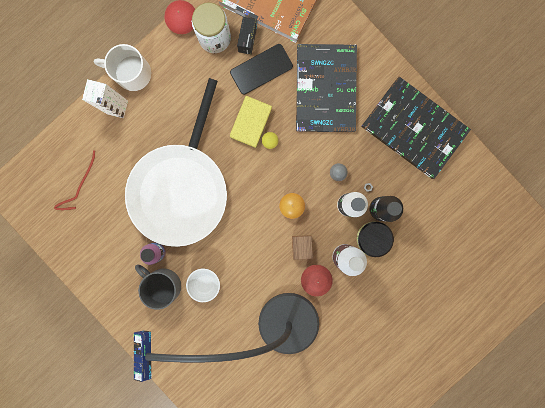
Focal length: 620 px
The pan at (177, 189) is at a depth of 1.51 metres.
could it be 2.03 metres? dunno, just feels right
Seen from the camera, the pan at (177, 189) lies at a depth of 1.51 metres.
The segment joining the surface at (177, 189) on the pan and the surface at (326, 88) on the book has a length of 0.43 metres.
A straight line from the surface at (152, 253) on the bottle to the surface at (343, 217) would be 0.46 metres long.
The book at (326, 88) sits 1.5 metres from the camera.
